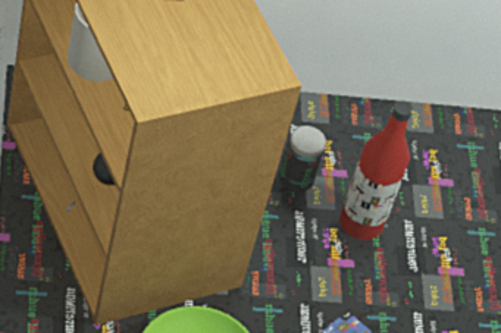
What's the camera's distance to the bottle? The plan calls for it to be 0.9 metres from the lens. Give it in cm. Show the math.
Real size ≈ 7.3 cm
Opposite edges: (358, 161), (401, 177)
Apparent size = √((401 − 358)² + (177 − 161)²) = 46 px
Focal length ≈ 1970 px
Depth = focal length × real size / apparent size = 1970 × 7.3 / 46 = 312.6 cm
